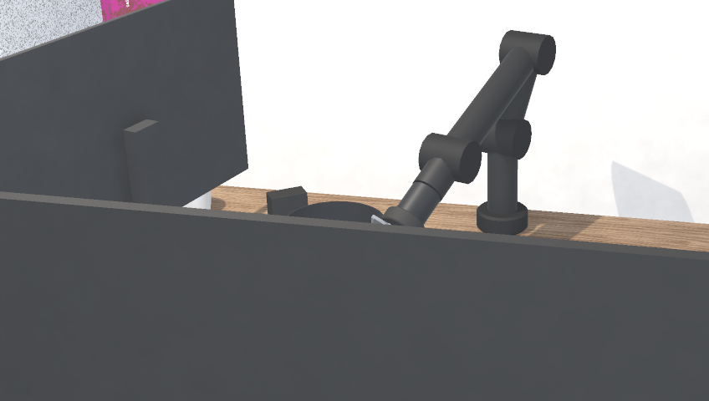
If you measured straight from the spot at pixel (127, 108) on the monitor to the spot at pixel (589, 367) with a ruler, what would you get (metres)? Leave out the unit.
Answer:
0.86
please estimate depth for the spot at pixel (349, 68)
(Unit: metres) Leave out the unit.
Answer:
2.37
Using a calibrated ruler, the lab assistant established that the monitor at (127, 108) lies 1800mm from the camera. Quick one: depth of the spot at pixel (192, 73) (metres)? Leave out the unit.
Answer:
1.92
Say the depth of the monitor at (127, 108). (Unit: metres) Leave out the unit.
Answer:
1.8
